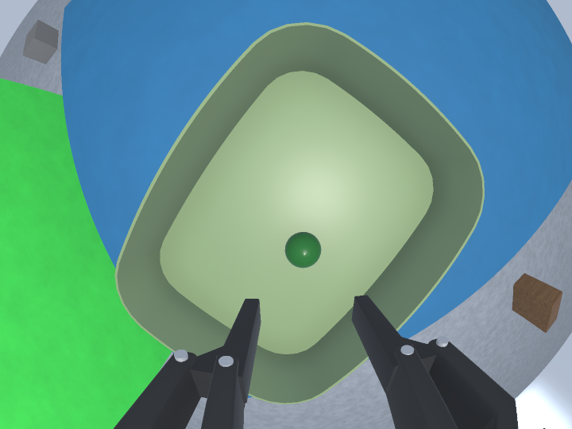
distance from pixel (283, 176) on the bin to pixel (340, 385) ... 143.3 cm
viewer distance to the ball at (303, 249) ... 18.7 cm
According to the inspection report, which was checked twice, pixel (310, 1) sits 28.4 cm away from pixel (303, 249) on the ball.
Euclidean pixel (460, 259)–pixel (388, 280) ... 12.1 cm
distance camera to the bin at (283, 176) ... 21.1 cm
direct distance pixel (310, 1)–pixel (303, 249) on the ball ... 28.4 cm
